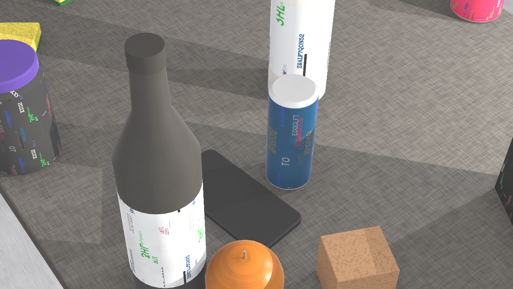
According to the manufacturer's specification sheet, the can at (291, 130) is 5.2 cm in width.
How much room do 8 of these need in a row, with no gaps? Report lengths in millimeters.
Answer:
416mm
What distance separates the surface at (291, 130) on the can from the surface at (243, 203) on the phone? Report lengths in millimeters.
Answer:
106mm
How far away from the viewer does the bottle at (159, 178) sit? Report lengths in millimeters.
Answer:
616mm
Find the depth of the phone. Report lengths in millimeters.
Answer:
842mm
